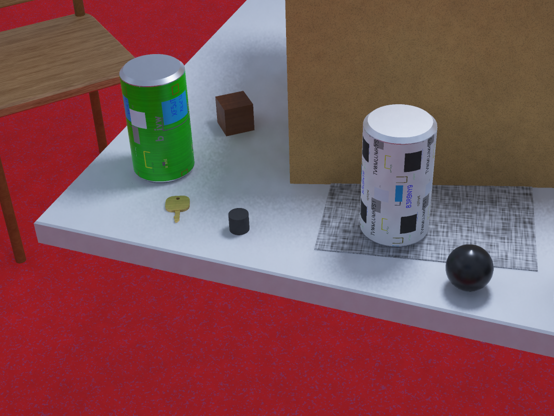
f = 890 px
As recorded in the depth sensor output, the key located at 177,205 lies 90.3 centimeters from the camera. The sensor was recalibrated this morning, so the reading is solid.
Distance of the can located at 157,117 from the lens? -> 89 centimeters
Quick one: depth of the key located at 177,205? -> 90.3 centimeters
